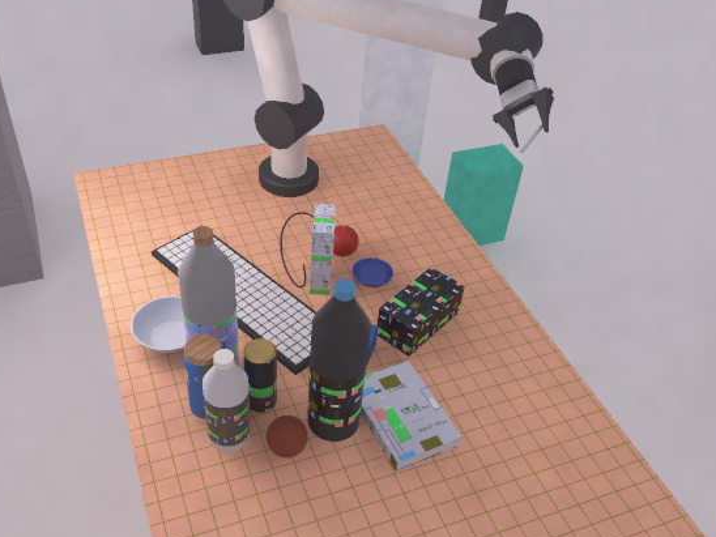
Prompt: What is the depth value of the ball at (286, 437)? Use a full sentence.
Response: The range from the camera to the ball at (286, 437) is 1165 mm.

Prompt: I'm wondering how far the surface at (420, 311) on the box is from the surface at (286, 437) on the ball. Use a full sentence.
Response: From the surface at (286, 437) on the ball to the surface at (420, 311) on the box it is 356 mm.

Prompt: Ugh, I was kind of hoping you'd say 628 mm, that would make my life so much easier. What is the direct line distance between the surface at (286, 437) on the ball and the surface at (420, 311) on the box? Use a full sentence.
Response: Going straight from the surface at (286, 437) on the ball to the surface at (420, 311) on the box covers 356 mm.

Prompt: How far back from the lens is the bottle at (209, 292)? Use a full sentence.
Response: The camera is separated from the bottle at (209, 292) by 1150 mm.

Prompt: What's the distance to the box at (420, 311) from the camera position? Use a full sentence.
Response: The box at (420, 311) is at a depth of 1374 mm.

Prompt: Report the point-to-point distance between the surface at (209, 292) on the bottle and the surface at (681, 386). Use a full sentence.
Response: A straight line from the surface at (209, 292) on the bottle to the surface at (681, 386) would be 1902 mm long.

